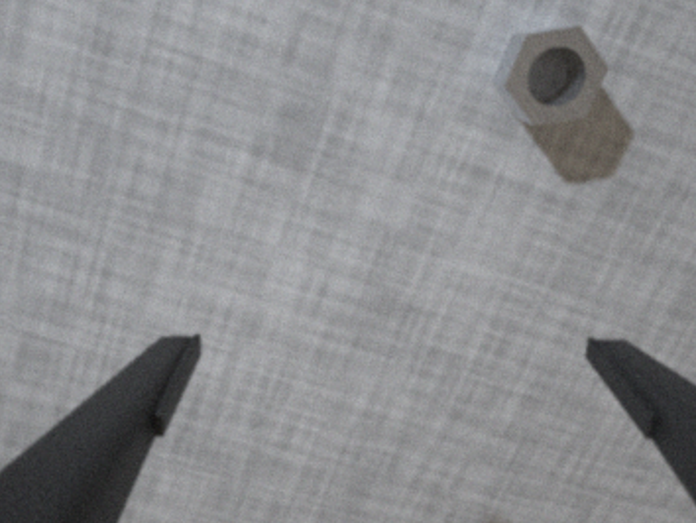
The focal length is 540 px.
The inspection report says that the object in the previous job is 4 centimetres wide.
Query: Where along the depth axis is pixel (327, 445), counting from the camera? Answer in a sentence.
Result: The range from the camera to pixel (327, 445) is 21 centimetres.
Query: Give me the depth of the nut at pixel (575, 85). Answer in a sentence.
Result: The distance from the camera to the nut at pixel (575, 85) is 15 centimetres.
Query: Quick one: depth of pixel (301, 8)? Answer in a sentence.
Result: In camera coordinates, pixel (301, 8) has a depth of 15 centimetres.
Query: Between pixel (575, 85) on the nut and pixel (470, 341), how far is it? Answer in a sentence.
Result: In the real scene, pixel (575, 85) on the nut and pixel (470, 341) are separated by 9 centimetres, point to point.
